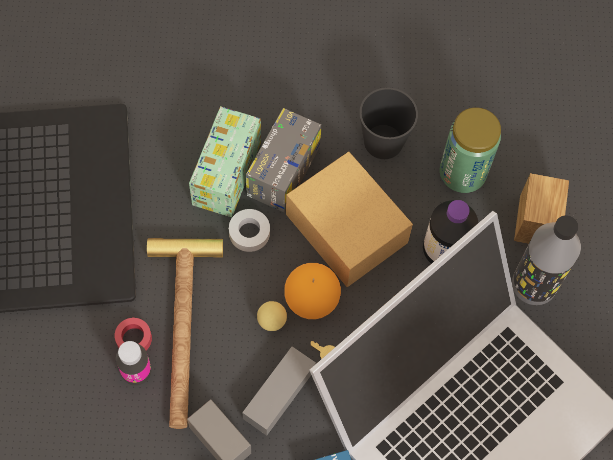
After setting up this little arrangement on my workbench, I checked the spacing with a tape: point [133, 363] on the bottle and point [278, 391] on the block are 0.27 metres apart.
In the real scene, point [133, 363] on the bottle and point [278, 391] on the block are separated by 0.27 metres, point to point.
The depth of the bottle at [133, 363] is 2.18 metres.
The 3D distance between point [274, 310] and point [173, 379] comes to 0.23 metres.
